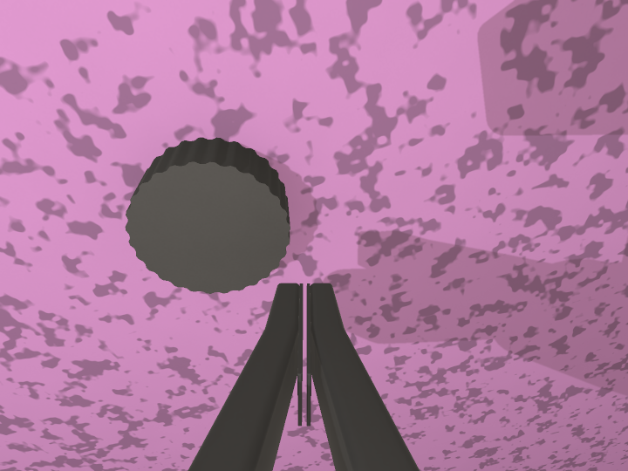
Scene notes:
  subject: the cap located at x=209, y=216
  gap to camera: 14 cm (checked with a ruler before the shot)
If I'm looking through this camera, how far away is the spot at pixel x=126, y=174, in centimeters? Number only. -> 15
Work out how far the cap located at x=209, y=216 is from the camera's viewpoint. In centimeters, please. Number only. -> 14
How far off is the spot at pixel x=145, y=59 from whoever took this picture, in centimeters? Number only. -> 12.8
